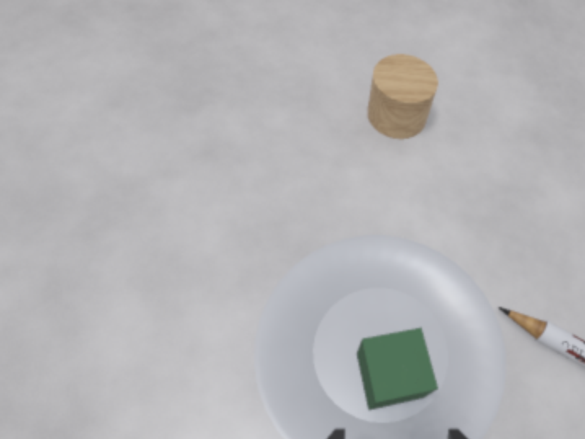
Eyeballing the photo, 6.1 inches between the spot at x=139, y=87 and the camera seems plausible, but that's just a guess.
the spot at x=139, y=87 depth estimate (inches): 14.6
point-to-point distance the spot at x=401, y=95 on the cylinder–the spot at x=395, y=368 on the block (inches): 7.6
